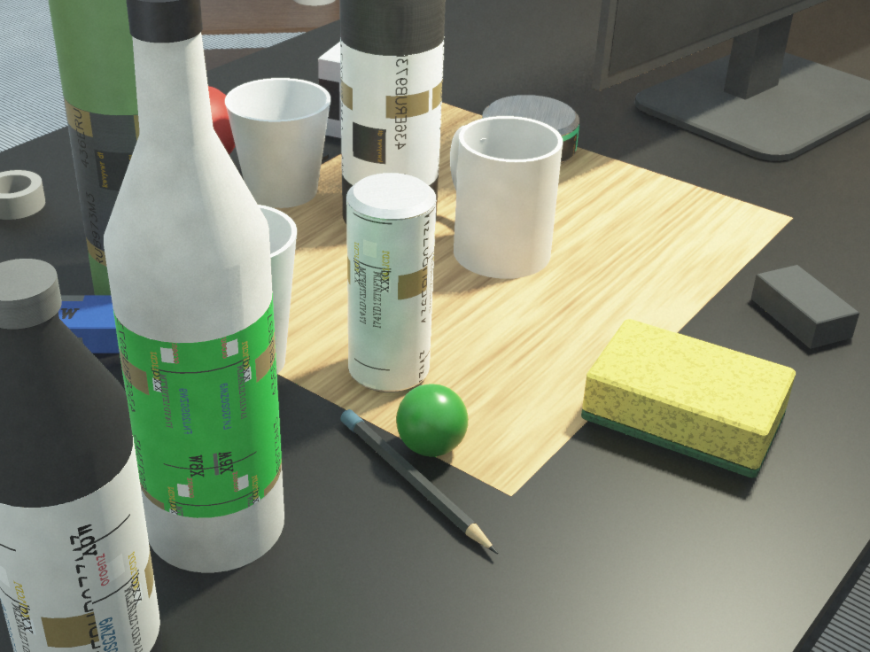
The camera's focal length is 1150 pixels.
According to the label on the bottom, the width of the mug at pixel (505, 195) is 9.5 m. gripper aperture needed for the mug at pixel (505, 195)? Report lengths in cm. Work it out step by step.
9.5 m can't be right, so I'll go by the picture.
Distance from the camera ~ 82.7 cm
Opposite edges: (456, 192), (555, 202)
Apparent size = sqrt((555 - 456)**2 + (202 - 192)**2) = 100 px
Physical size = distance from the camera * apparent size / focal length = 82.7 * 100 / 1150 = 7.2 cm
